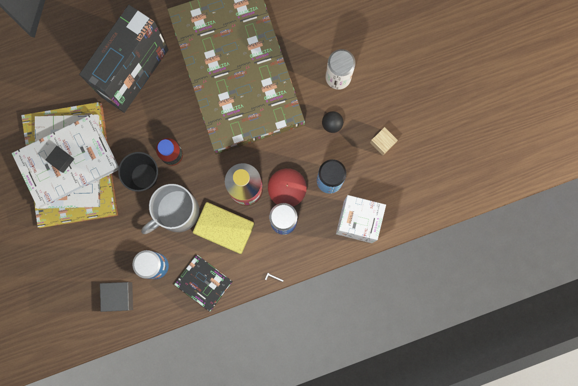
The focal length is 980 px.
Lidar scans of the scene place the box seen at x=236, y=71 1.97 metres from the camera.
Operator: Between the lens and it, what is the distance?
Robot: 1.97 metres
